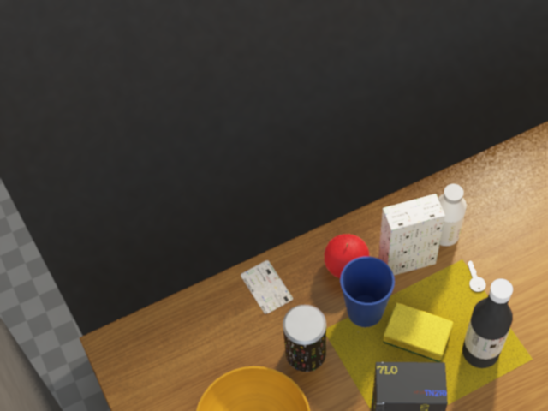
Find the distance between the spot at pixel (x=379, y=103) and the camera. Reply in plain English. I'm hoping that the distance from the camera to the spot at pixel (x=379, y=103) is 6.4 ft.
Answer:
About 6.9 ft from the camera.
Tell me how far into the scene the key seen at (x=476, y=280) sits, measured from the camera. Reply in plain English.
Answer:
Around 5.6 ft.
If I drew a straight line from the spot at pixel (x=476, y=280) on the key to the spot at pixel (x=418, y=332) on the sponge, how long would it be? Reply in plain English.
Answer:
Roughly 0.5 ft in a straight line.
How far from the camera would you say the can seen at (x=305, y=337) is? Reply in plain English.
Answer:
It's 5.1 ft away.
